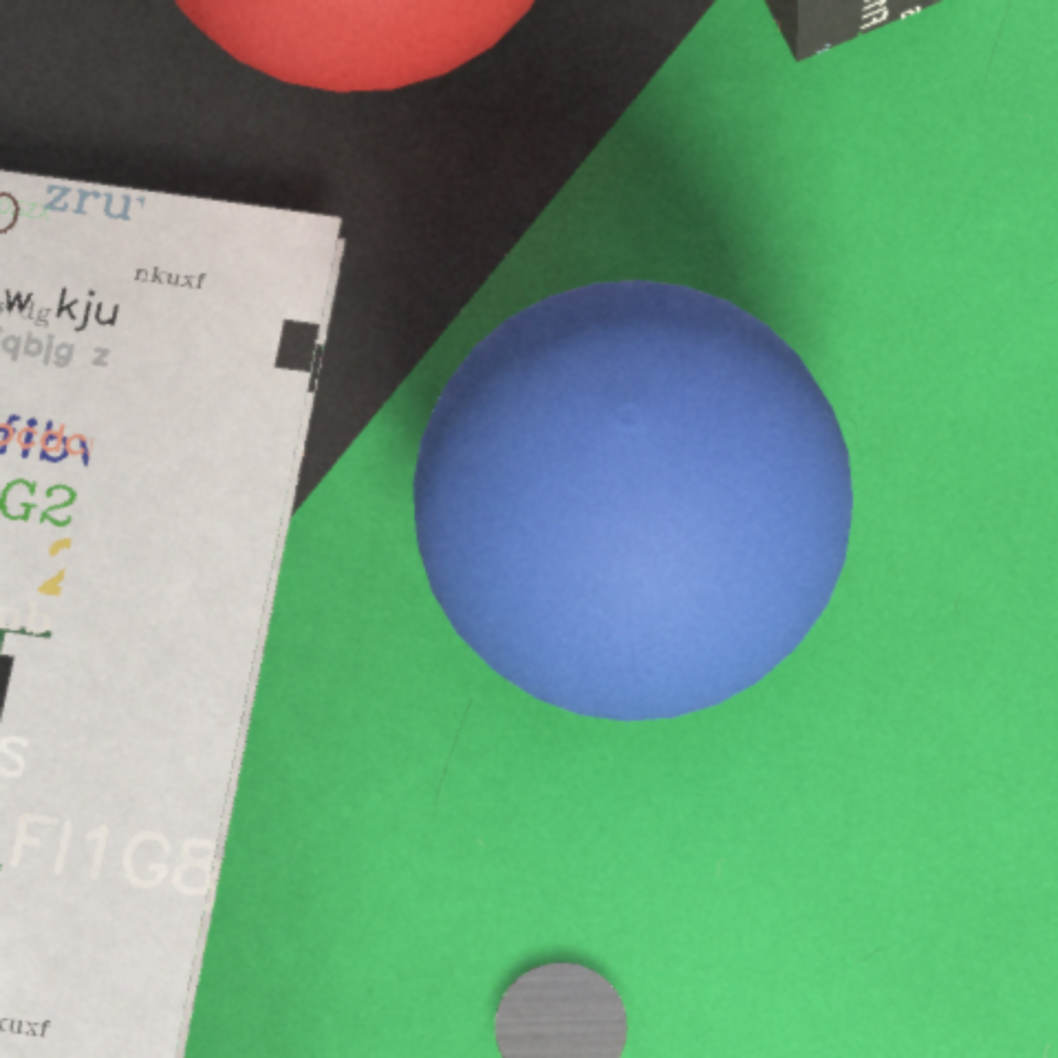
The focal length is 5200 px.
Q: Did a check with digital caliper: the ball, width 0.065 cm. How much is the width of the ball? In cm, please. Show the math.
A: 0.065 cm can't be right, so I'll go by the picture.
Depth: about 77.8 cm
Edges: (415, 500), (851, 500)
Size in pixels = 851 - 415 = 436 px
Real size = depth * size in pixels / focal length = 77.8 * 436 / 5200 = 6.5 cm
